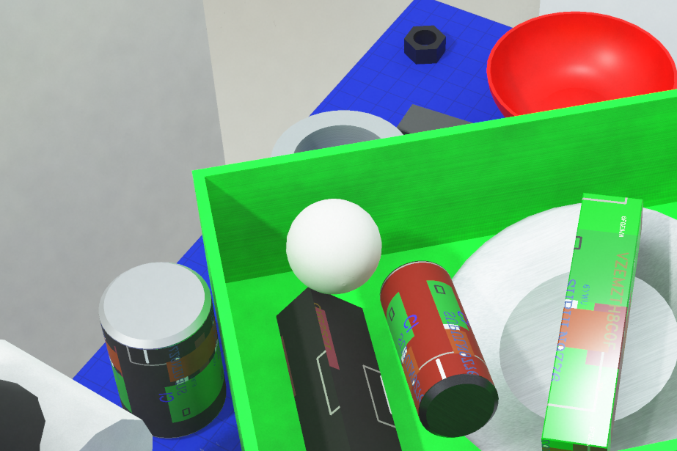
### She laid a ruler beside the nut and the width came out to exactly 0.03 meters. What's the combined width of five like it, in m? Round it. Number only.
0.15

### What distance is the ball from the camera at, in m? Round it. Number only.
0.81

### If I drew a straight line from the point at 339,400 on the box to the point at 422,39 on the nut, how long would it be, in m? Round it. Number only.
0.37

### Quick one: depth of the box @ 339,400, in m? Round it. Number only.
0.79

